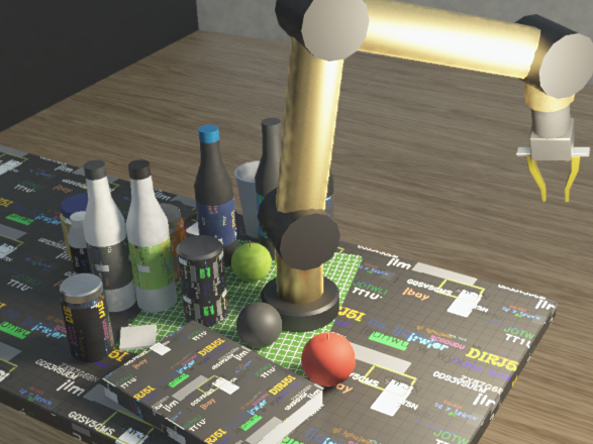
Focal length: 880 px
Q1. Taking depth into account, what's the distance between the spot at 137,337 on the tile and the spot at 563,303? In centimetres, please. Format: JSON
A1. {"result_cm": 178.9}

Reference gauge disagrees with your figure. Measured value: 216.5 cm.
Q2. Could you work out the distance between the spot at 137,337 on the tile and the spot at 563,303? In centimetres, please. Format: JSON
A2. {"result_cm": 216.5}

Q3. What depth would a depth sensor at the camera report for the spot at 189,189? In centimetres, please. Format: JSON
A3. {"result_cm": 417.1}

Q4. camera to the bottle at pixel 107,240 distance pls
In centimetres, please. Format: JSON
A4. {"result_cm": 152.7}

